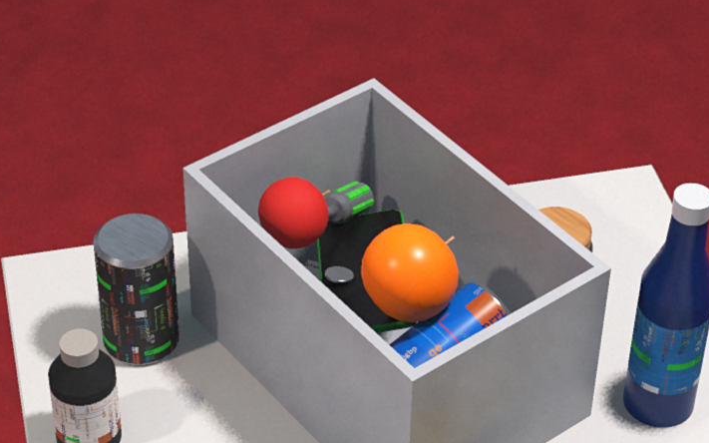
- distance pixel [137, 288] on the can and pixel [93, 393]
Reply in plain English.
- Measured in 3D, the distance from pixel [137, 288] on the can to pixel [93, 393] is 0.11 metres.
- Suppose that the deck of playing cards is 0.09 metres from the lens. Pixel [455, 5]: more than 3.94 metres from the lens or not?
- No.
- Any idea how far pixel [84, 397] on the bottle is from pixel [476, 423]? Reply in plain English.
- Pixel [84, 397] on the bottle and pixel [476, 423] are 0.31 metres apart.
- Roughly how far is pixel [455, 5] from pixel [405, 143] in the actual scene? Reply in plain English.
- The 3D distance between pixel [455, 5] and pixel [405, 143] comes to 1.46 metres.
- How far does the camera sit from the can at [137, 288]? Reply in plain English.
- The depth of the can at [137, 288] is 1.61 metres.
